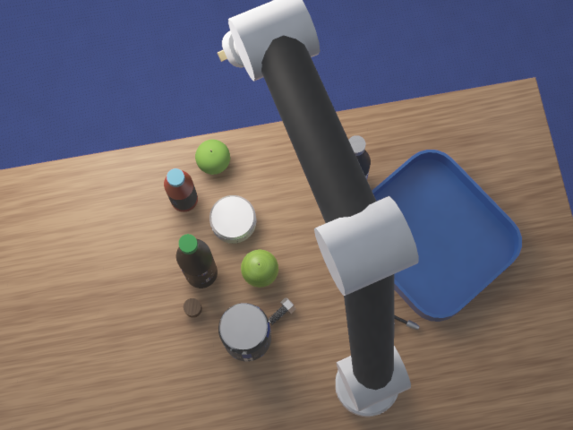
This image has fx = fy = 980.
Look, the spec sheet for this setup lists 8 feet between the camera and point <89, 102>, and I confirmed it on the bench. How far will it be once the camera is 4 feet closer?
That comes to 4 feet.

